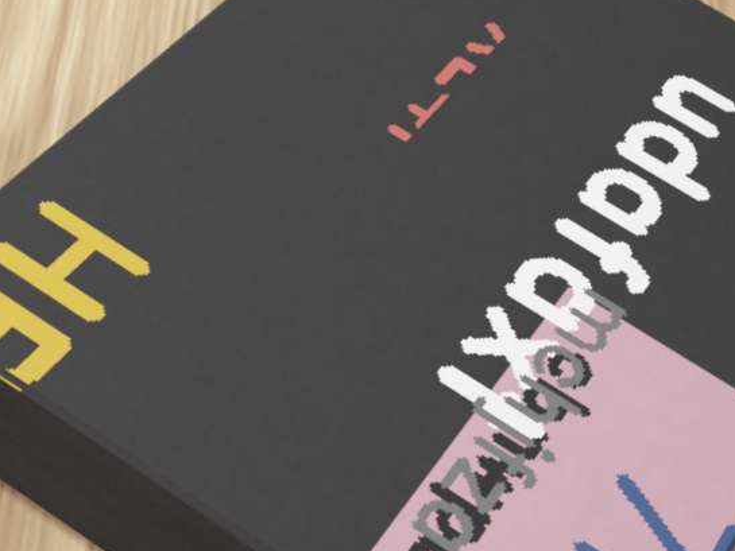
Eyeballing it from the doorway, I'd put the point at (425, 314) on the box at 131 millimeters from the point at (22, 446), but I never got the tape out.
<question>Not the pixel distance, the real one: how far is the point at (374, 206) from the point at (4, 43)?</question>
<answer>68 millimeters</answer>
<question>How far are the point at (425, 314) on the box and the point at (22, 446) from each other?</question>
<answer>48 millimeters</answer>
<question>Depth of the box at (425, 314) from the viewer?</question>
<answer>191 millimeters</answer>
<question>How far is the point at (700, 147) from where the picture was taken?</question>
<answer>218 millimeters</answer>
